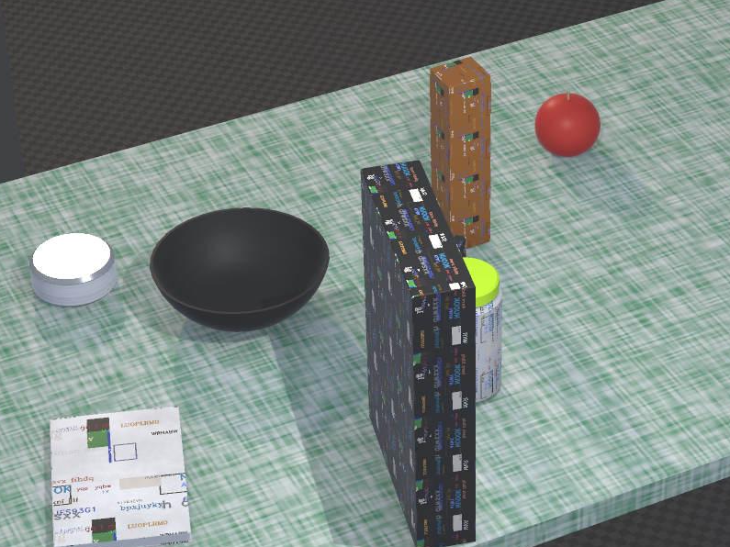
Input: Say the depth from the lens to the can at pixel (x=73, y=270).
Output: 2.31 metres
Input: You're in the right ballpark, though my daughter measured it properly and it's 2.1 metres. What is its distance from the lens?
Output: 2.1 metres
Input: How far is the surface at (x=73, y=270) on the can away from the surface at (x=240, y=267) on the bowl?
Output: 0.15 metres
